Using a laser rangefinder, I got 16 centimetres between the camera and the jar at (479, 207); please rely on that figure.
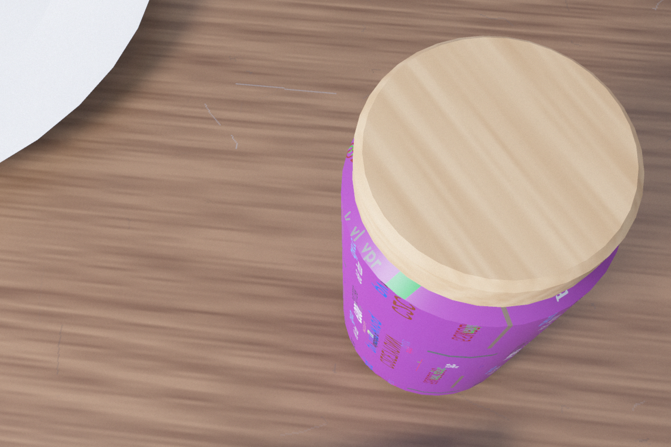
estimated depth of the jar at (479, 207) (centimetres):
16
